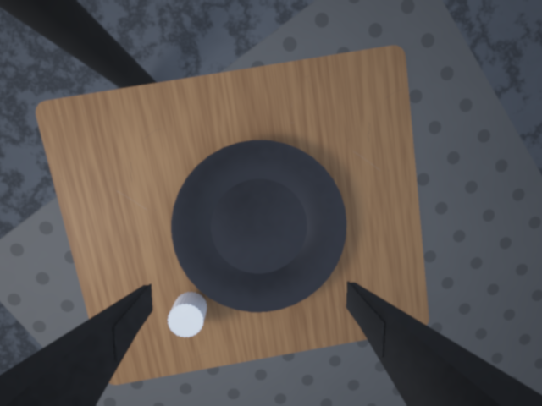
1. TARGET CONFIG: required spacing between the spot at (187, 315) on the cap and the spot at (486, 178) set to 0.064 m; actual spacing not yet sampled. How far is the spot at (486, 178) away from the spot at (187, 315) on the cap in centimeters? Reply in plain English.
About 39.4 cm.
